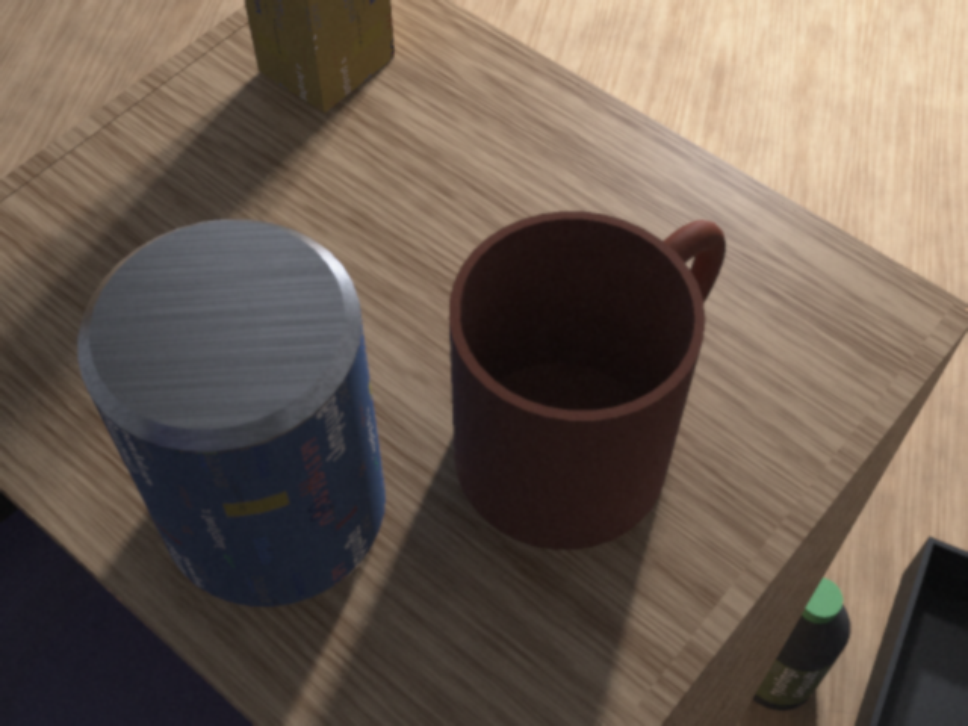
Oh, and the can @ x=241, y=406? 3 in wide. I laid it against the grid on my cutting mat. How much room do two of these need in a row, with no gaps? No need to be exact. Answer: 6 in
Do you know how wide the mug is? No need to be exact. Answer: 3 in
